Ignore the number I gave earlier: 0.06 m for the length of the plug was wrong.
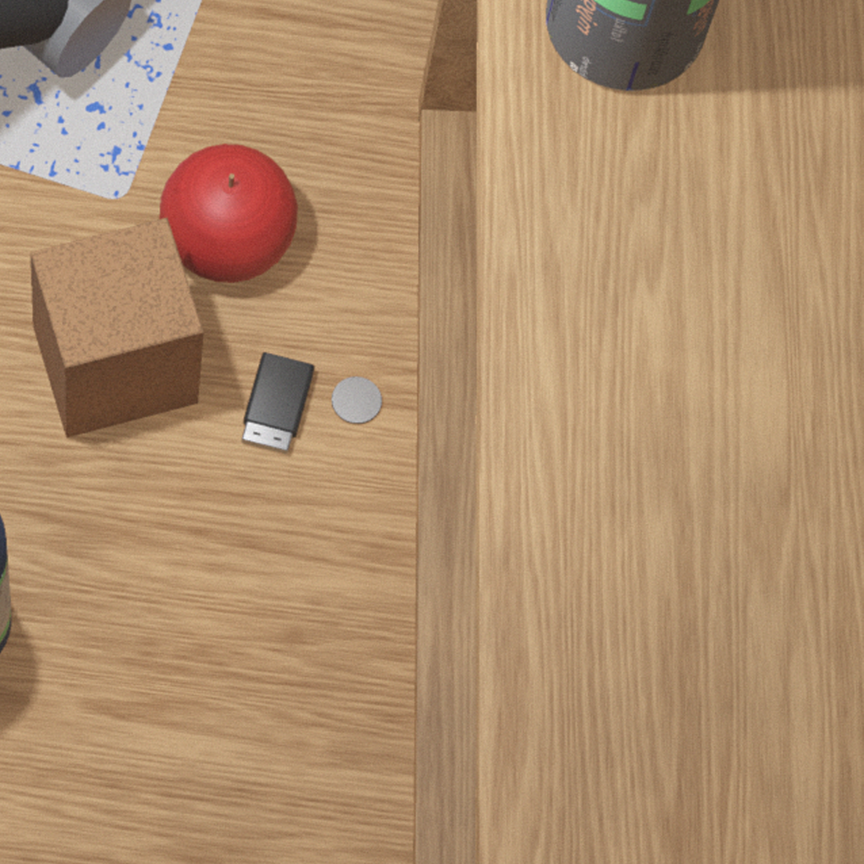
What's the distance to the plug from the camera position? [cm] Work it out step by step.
Actual size ≈ 4.6 cm
Edges: (264, 447), (289, 358)
Size in the image = √((289 − 264)² + (447 − 358)²) = 92 px
Focal length ≈ 3380 px
Depth = focal length × actual size ÷ size in the image = 3380 × 4.6 ÷ 92 = 169.0 cm
